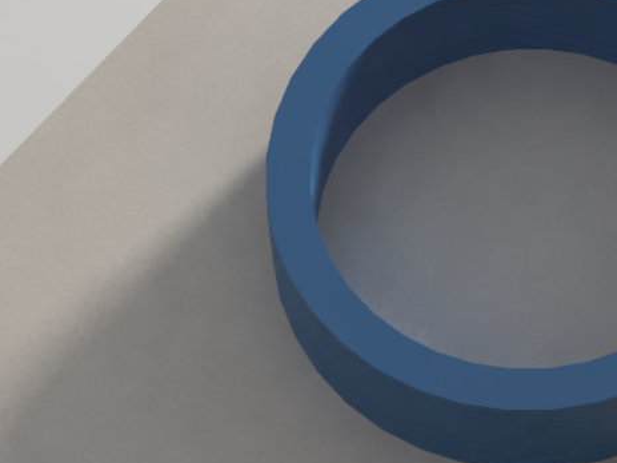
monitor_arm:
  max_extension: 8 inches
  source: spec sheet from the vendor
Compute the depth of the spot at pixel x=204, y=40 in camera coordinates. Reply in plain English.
Roughly 41.5 inches.
